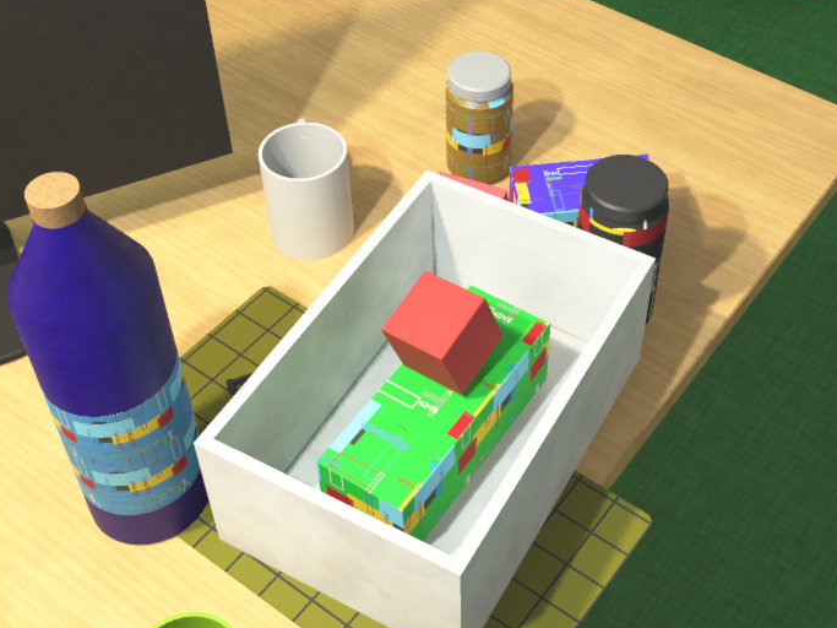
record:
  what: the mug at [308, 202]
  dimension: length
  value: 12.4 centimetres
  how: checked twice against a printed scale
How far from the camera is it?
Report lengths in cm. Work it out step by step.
Real size = 12.4 cm (from the question)
Edge pixels: (299, 121), (314, 258)
Size in pixels = sqrt((314 - 299)^2 + (258 - 121)^2) = 138 px
Focal length ≈ 1260 px
Distance = focal length * real size / size in pixels = 1260 * 12.4 / 138 = 113.2 cm
